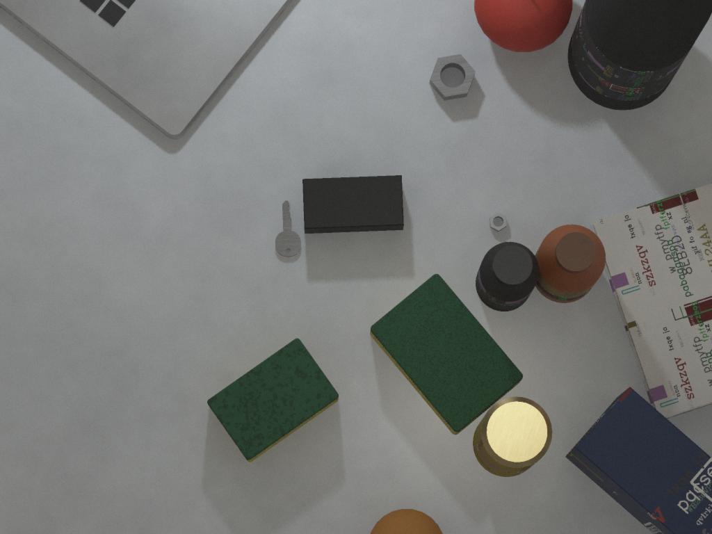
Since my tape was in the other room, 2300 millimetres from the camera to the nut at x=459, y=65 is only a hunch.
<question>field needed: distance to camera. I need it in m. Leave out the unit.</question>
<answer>2.17</answer>
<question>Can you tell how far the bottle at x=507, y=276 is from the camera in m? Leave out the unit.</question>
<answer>2.05</answer>
